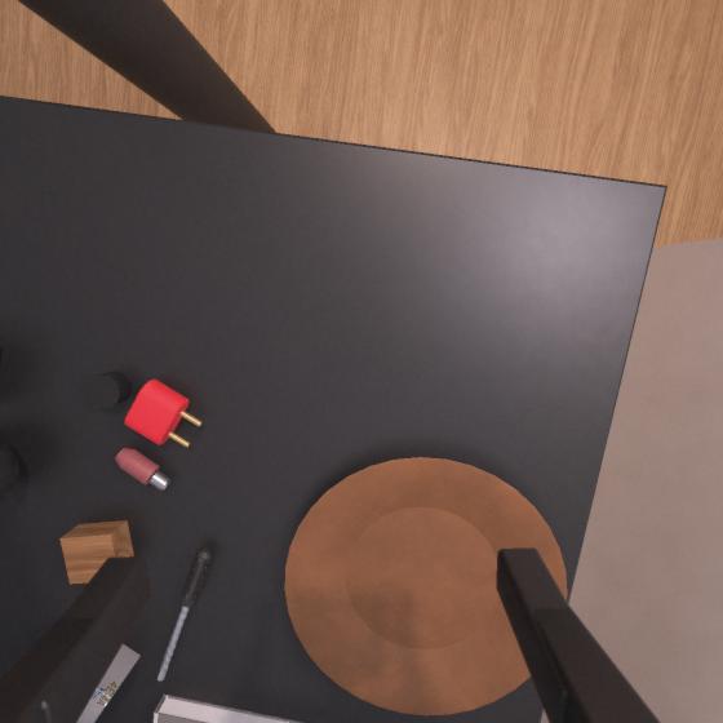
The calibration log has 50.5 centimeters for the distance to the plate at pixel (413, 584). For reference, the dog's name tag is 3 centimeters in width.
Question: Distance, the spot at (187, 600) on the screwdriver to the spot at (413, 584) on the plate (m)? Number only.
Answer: 0.225

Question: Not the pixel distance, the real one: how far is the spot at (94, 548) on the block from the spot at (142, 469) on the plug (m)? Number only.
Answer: 0.092

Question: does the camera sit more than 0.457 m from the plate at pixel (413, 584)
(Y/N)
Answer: Y

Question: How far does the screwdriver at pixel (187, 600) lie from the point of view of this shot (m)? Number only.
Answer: 0.515

